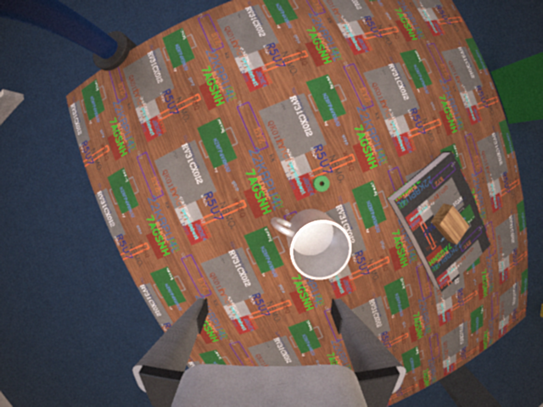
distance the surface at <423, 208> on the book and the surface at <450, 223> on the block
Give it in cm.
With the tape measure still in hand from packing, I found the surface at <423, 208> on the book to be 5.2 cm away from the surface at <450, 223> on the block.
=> 5.2 cm
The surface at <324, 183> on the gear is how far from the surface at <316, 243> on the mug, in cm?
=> 9.7 cm
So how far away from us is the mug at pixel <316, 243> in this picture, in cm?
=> 41.8 cm
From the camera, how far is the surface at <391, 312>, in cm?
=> 44 cm
